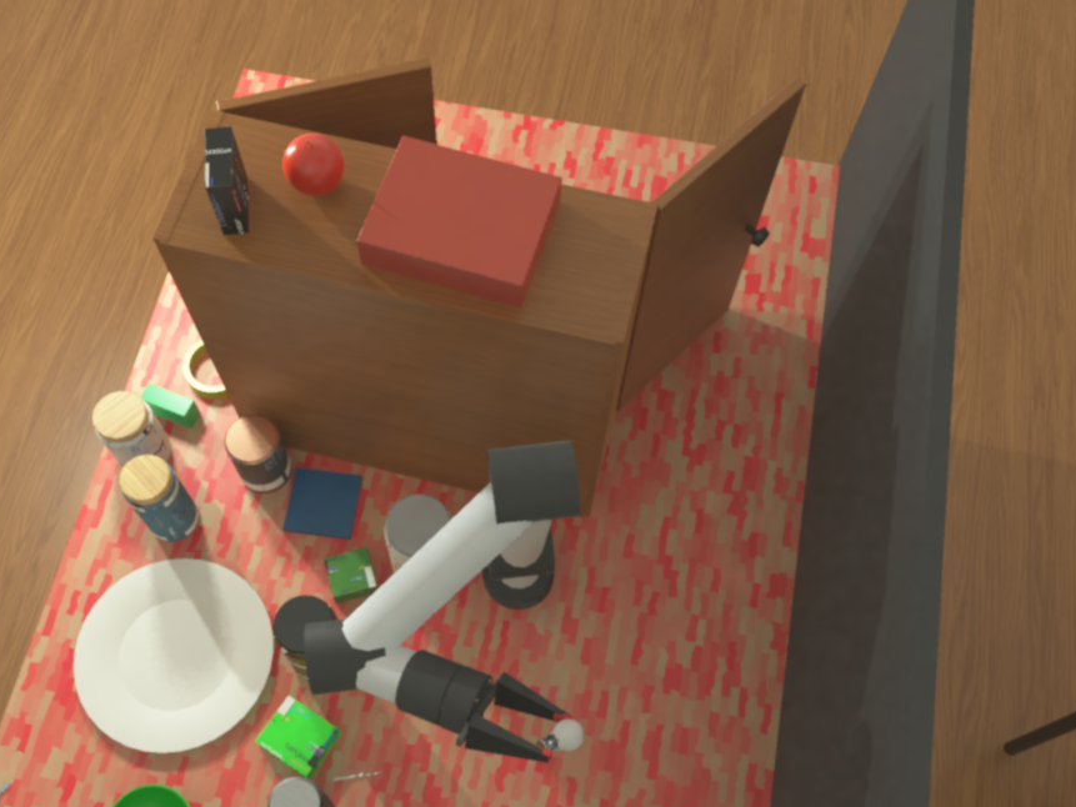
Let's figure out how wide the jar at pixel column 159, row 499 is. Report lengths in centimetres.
About 6.6cm
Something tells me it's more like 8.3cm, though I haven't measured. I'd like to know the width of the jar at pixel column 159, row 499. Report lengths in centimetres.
About 6.6cm
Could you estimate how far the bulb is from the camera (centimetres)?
About 113.2cm
